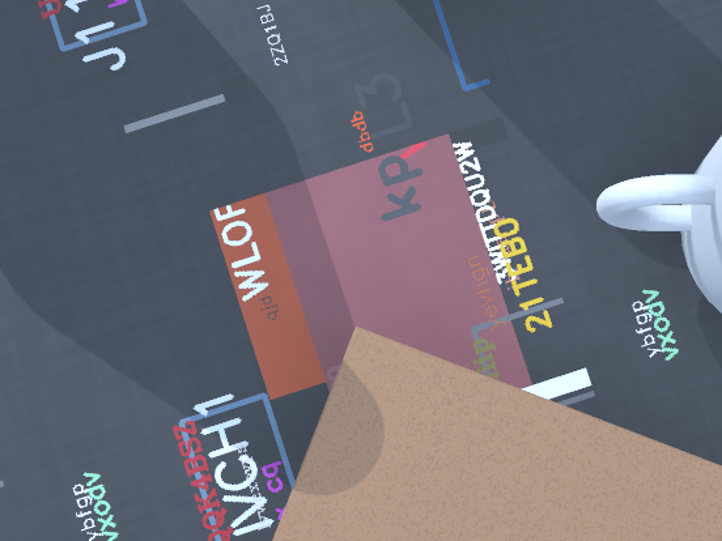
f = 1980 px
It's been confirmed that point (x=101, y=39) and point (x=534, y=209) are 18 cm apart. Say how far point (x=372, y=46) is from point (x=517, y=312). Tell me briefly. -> 11.8 cm
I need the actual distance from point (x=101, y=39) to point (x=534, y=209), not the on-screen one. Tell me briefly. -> Using the given value, 18 cm.
